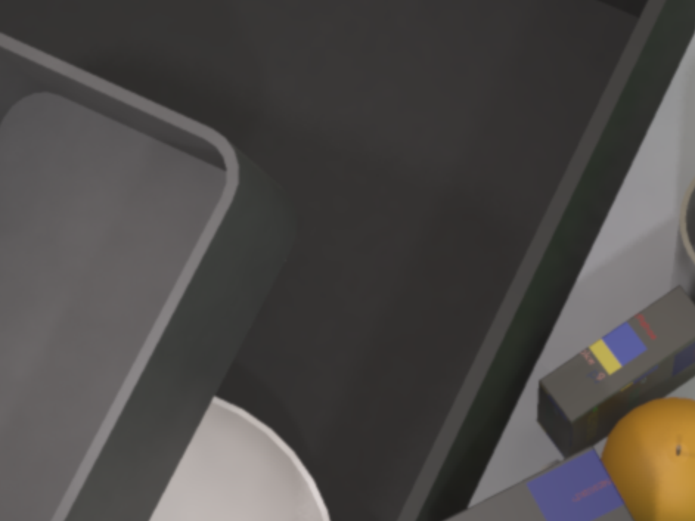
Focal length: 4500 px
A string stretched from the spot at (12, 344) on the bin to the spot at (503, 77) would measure 0.3 metres.
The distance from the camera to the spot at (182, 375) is 2.2 metres.
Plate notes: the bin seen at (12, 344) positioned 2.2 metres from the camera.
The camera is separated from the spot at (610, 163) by 2.2 metres.
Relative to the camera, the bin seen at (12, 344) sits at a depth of 2.2 metres.
